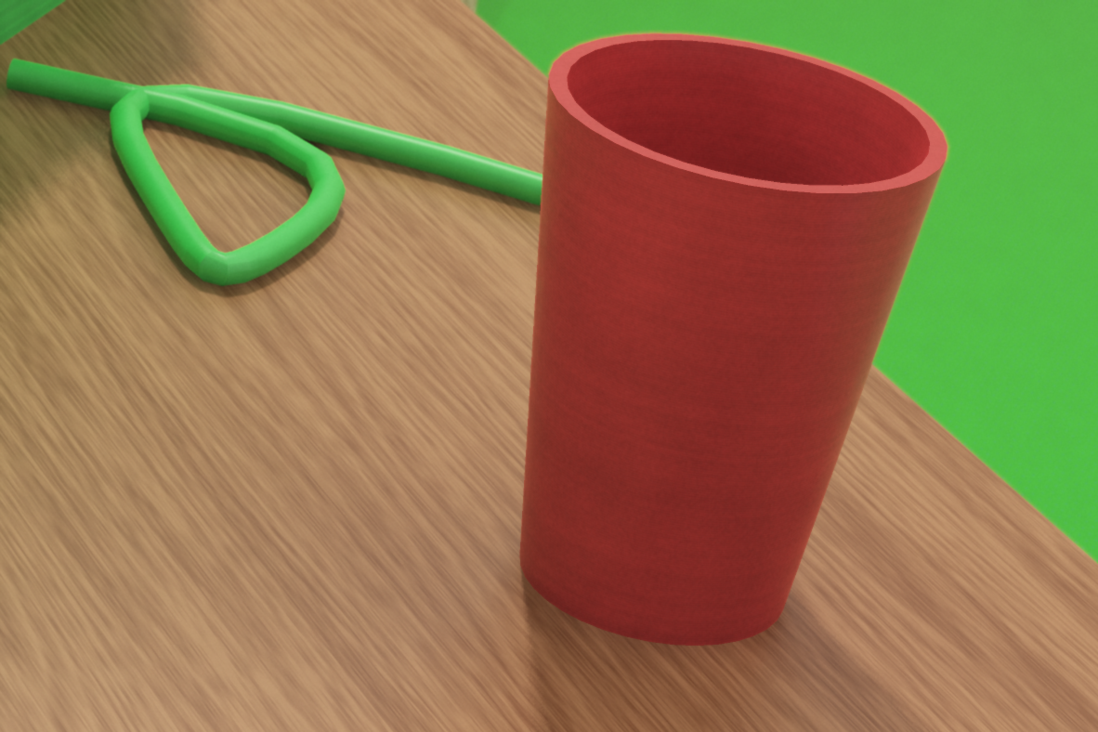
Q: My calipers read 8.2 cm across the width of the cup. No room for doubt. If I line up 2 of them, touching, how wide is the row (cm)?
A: 16.4
